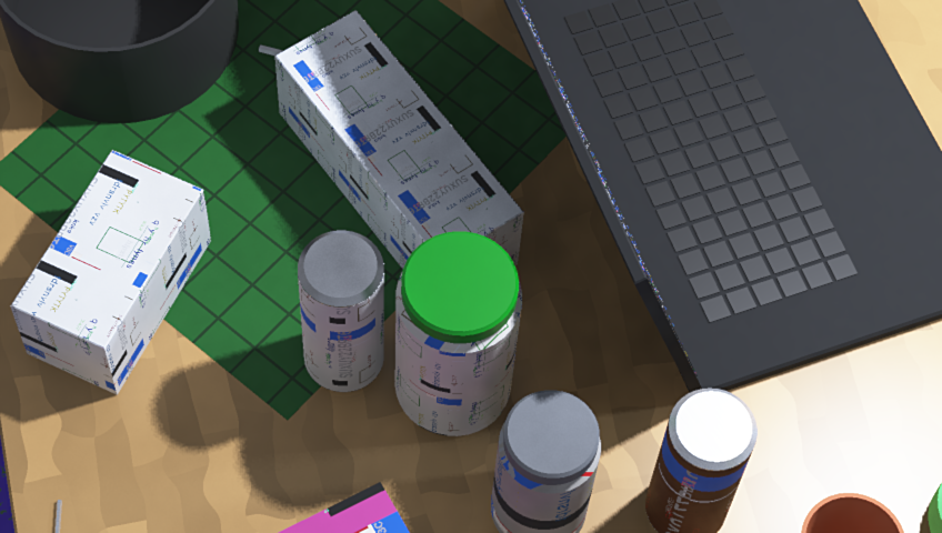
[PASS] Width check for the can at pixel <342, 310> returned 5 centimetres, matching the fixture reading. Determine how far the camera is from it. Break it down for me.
Physical span ~ 5.0 cm (as stated)
Edges: (301, 311), (383, 311)
Span in pixels = 383 - 301 = 82 px
Focal length ~ 2100 px
Distance = focal length * physical span / span in pixels = 2100 * 5.0 / 82 = 128.0 cm
